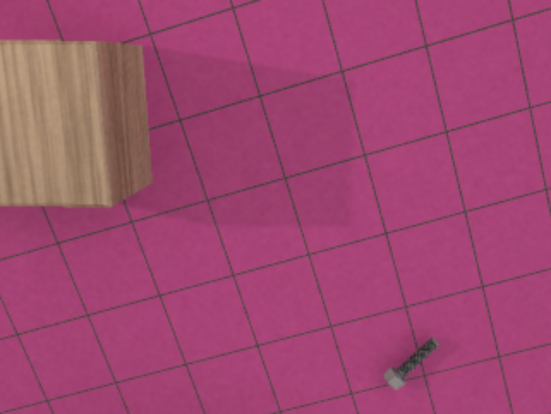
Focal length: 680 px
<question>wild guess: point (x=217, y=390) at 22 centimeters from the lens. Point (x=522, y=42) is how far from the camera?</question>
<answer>19.5 centimeters</answer>
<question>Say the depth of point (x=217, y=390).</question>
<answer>22.6 centimeters</answer>
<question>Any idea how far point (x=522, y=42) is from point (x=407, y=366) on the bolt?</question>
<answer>10.3 centimeters</answer>
